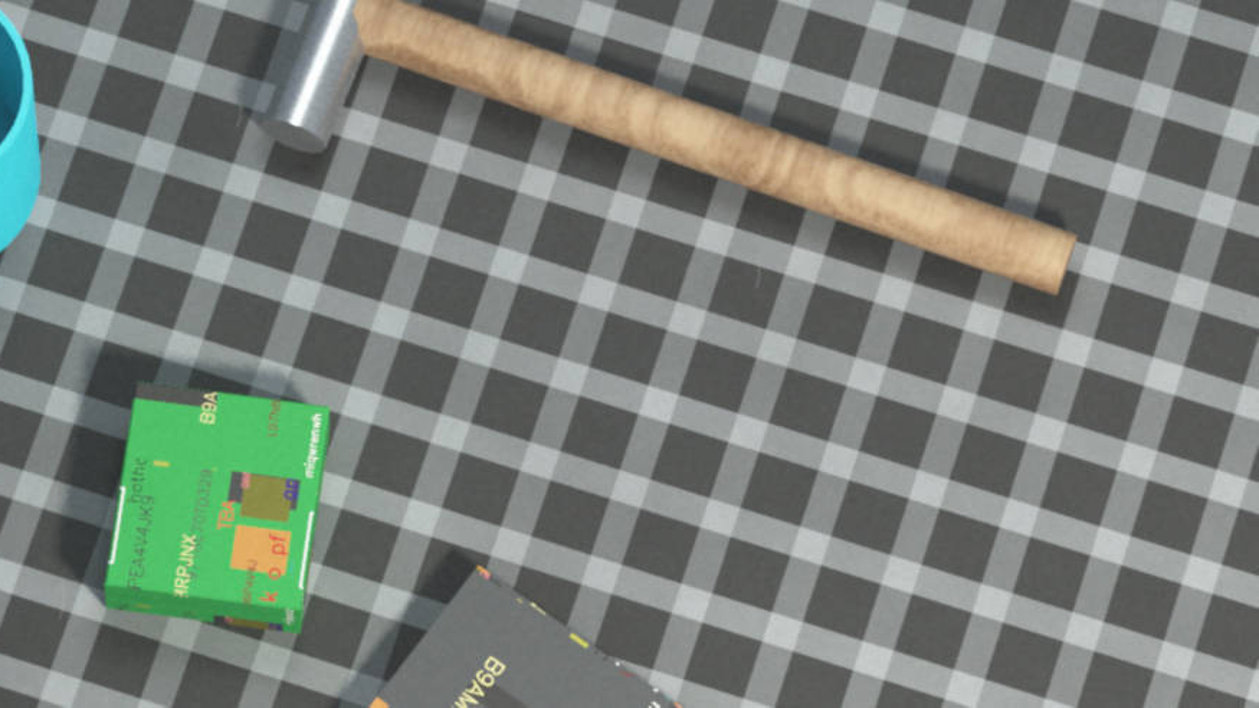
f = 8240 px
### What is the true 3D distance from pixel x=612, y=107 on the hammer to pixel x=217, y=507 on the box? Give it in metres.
~0.22 metres

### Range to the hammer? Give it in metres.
~3.19 metres

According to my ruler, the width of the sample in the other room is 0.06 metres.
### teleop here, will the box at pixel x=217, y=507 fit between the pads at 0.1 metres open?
Yes

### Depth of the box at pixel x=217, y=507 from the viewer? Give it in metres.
~3.12 metres

